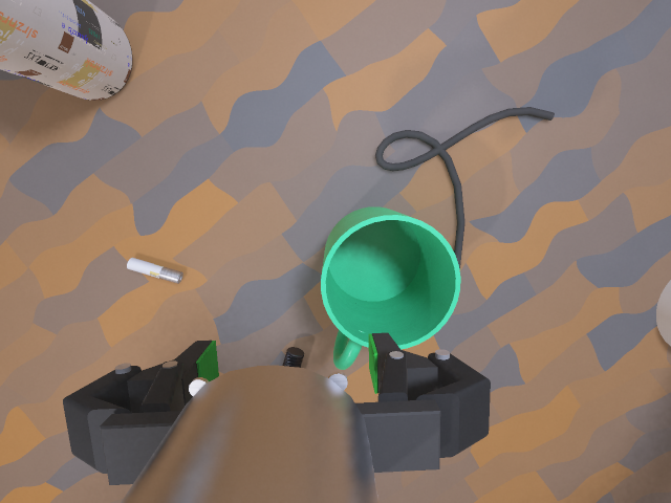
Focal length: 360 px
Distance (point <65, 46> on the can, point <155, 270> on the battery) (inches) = 6
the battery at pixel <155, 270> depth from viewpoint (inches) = 12
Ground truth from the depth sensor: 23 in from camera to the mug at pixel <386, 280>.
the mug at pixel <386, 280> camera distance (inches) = 23
